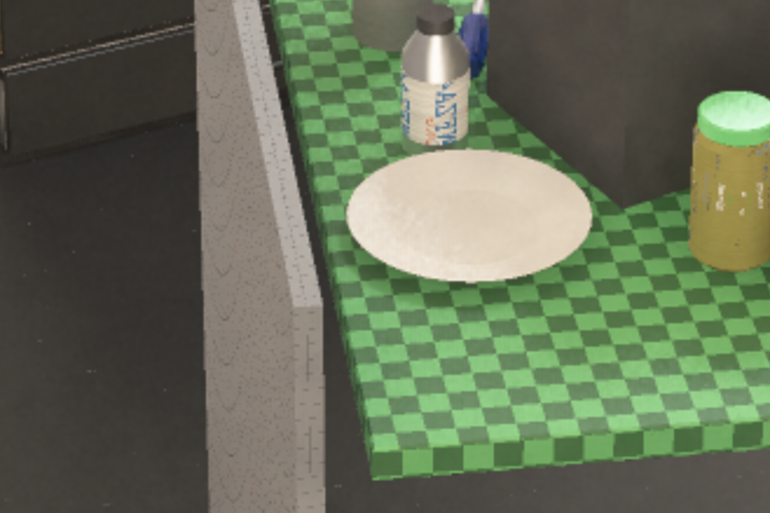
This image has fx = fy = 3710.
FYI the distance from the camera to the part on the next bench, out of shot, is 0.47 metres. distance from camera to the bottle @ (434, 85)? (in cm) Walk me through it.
Physical size ≈ 5.0 cm
Edges: (403, 79), (466, 79)
Size in pixels = 466 - 403 = 63 px
Depth = focal length * physical size / size in pixels = 3710 * 5.0 / 63 = 294.4 cm
